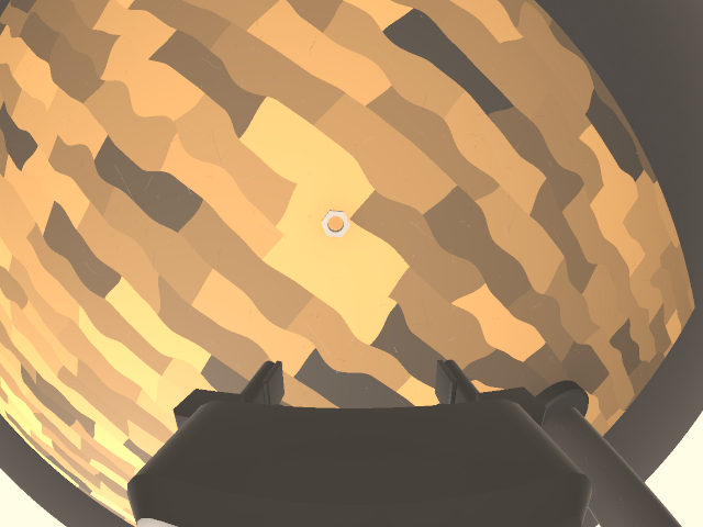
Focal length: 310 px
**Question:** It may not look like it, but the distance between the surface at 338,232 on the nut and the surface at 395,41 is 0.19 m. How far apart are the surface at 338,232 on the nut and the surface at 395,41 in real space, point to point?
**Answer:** I get 0.19 m.

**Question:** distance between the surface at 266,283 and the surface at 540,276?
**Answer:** Straight line: 0.292 m.

